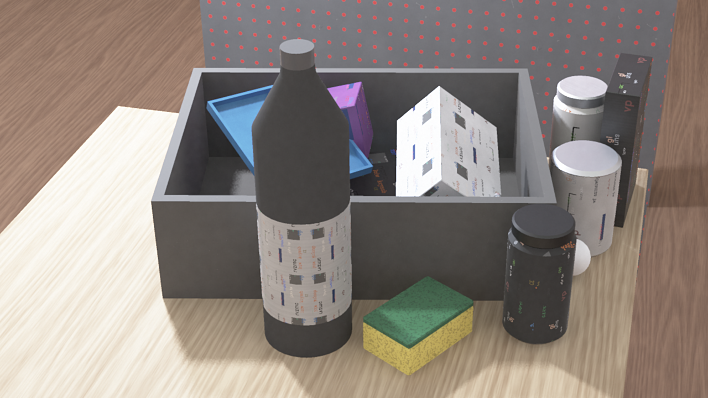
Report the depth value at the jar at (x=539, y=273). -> 1120mm
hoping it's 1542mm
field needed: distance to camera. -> 1120mm
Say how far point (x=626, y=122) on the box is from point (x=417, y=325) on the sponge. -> 337mm
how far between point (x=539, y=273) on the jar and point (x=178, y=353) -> 359mm
